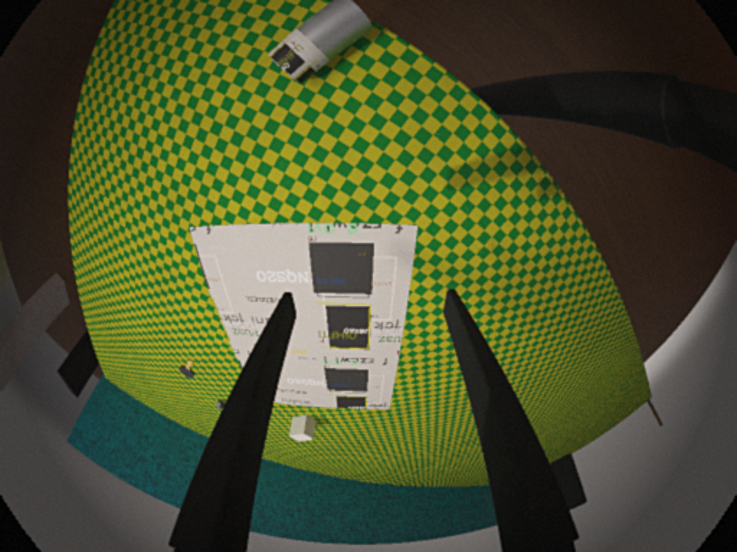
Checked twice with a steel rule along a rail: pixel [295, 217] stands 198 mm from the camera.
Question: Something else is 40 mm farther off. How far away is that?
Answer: That would be 238 mm.

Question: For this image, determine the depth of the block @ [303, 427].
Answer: The depth is 354 mm.

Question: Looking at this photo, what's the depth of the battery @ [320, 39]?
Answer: 105 mm.

